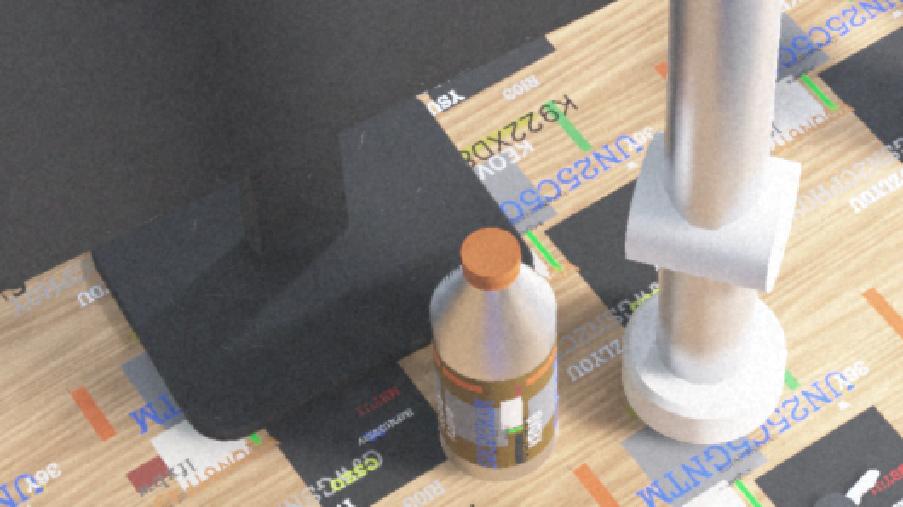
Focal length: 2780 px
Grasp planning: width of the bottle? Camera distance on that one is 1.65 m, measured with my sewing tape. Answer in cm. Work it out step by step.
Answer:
Depth = 165.0 cm (given)
Edge pixels: (433, 354), (556, 354)
Apparent span = 556 - 433 = 123 px
Real span = depth * apparent span / focal length = 165.0 * 123 / 2780 = 7.3 cm
